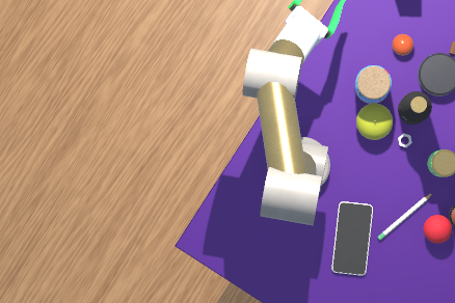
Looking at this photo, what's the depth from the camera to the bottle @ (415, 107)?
about 2.9 m
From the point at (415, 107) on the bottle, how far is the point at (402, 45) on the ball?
about 0.2 m
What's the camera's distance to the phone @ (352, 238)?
about 3.2 m
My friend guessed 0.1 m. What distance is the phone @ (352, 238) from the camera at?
about 3.2 m
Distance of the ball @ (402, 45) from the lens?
about 3.1 m
